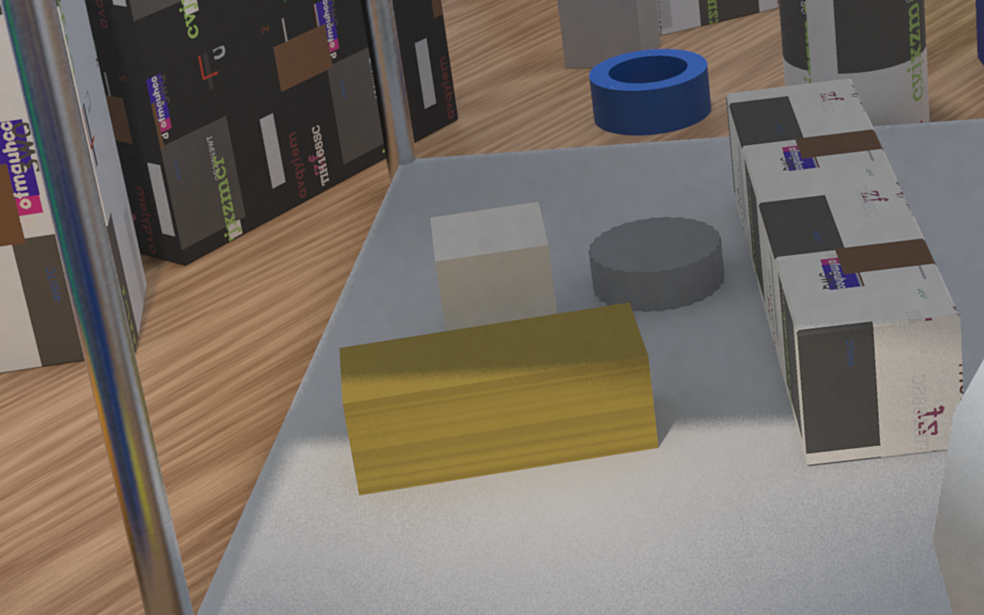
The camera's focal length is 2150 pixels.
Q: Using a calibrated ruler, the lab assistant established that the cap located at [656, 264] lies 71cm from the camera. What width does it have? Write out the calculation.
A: Depth ≈ 71.0 cm (as stated)
Edges: (591, 270), (722, 258)
Size in the image = √((722 − 591)² + (270 − 258)²) = 132 px
True size = depth × size in the image ÷ focal length = 71.0 × 132 ÷ 2150 = 4.4 cm
